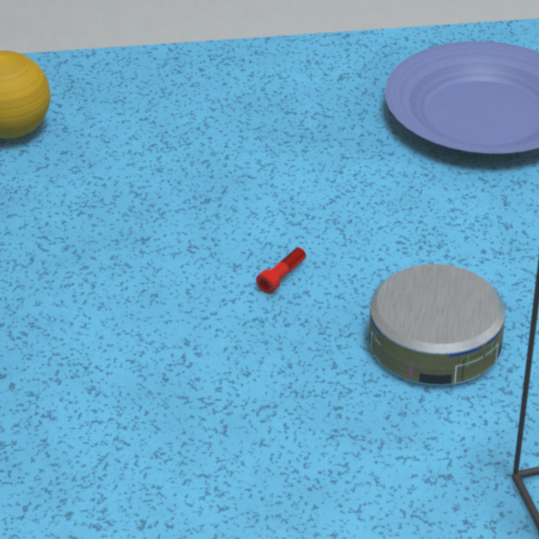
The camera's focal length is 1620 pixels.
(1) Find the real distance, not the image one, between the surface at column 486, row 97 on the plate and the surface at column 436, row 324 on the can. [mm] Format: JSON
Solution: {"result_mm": 307}
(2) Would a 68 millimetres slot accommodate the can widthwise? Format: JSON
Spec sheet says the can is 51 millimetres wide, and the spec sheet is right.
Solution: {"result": true}
